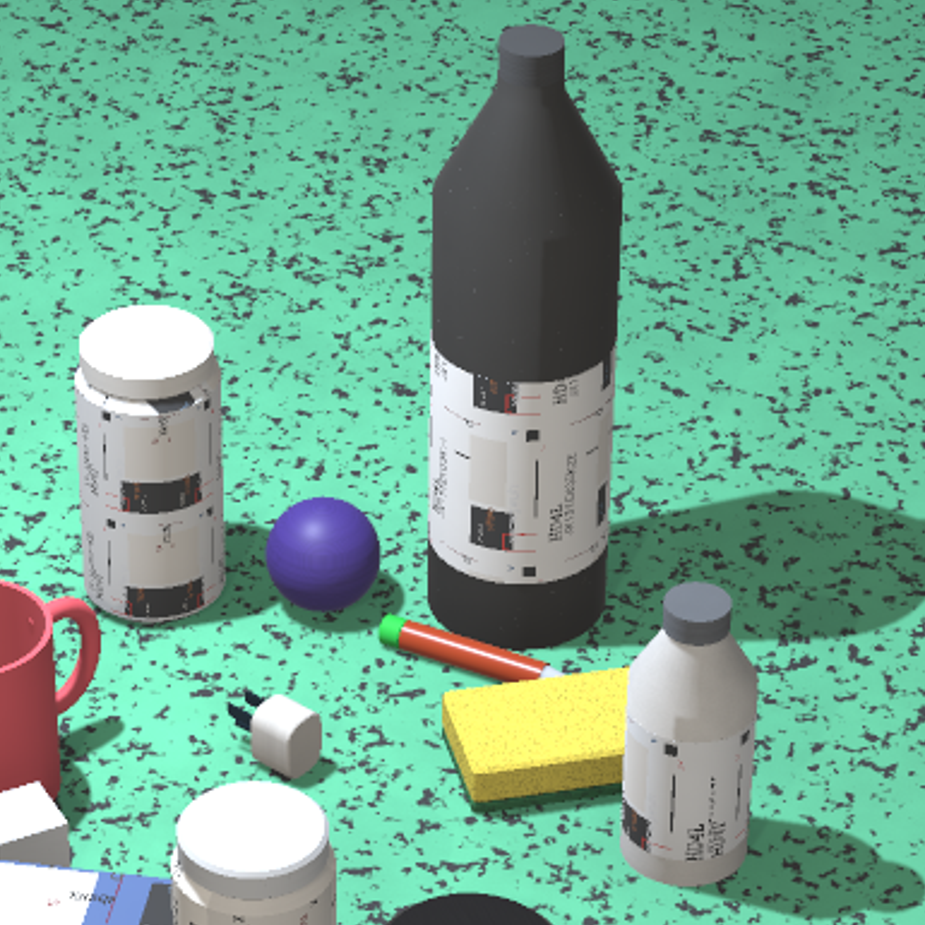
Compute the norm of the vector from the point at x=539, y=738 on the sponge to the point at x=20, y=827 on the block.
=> 25 cm
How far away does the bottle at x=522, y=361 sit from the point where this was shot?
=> 200 cm
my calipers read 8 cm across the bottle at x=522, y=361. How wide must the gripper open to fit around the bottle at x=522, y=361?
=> 8 cm
